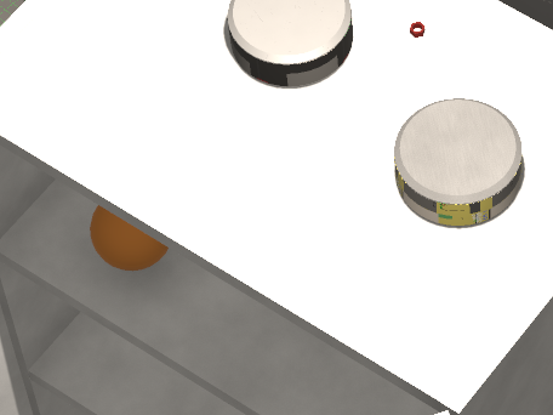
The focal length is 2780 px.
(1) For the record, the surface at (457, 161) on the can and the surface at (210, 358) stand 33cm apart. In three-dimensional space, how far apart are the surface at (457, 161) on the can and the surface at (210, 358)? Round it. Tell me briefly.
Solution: Using the given value, 33cm.
